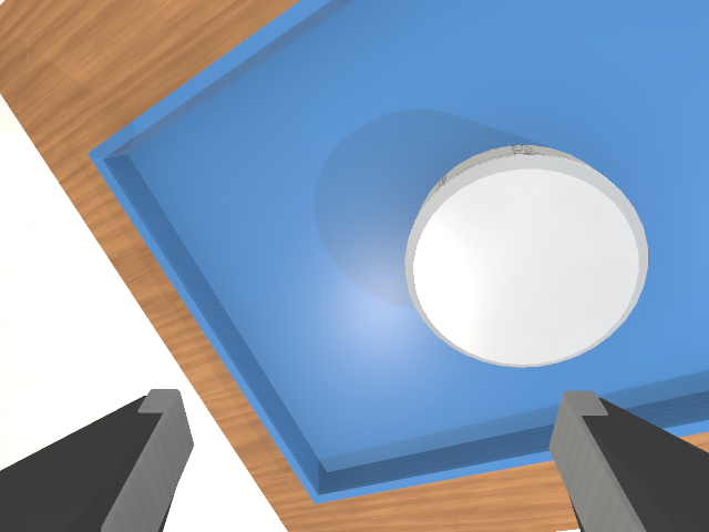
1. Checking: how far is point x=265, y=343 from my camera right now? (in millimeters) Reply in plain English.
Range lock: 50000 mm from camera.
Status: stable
I think there's been a mix-up: it looks like 247 mm, not 50000 mm.
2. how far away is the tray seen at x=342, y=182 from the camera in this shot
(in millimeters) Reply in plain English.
About 202 mm.
